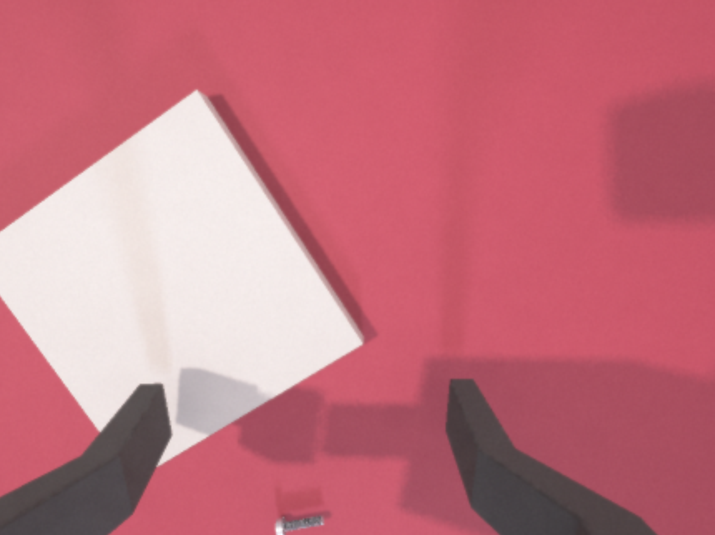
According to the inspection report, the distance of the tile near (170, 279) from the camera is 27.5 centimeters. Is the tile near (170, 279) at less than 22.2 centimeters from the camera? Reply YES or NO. NO
